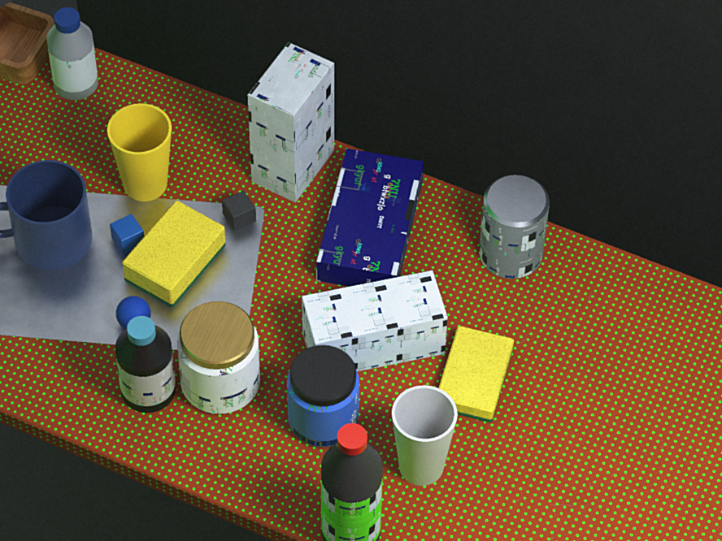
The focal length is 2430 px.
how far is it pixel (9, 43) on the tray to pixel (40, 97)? 0.09 m
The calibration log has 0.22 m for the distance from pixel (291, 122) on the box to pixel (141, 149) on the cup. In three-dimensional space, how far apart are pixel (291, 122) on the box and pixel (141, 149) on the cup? 0.22 m
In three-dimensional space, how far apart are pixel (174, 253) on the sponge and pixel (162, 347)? 0.18 m
